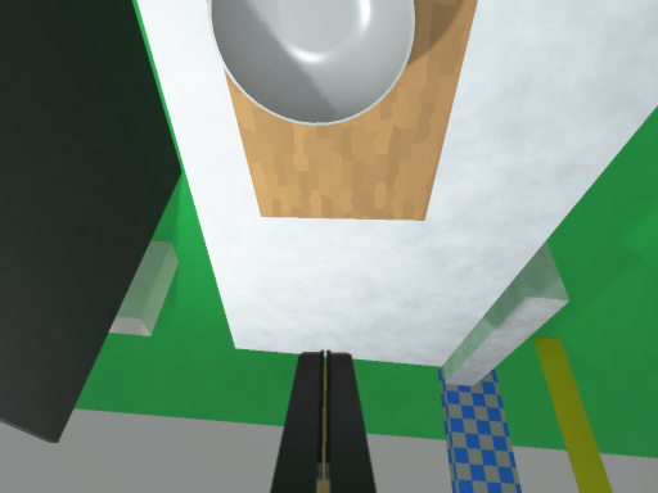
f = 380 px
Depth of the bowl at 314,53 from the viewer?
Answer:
385 millimetres.
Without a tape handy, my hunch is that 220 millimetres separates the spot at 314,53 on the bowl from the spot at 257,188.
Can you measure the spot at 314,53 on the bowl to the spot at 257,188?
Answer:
211 millimetres.
